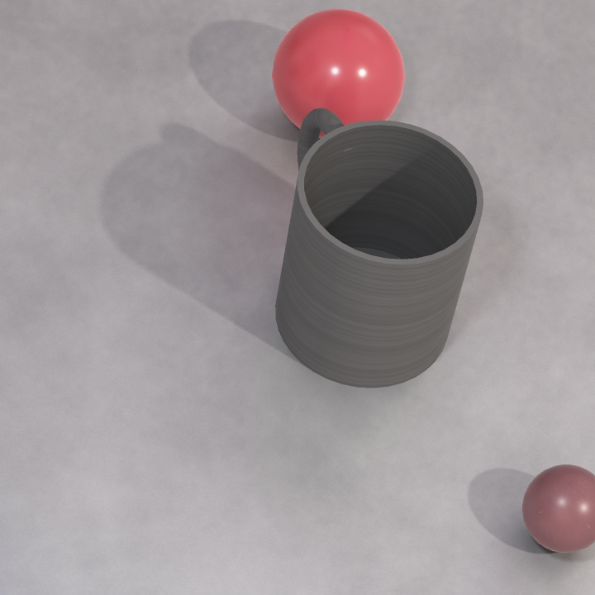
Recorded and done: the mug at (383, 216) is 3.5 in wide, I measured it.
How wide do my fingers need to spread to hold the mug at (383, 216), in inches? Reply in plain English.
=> 3.5 in wide.
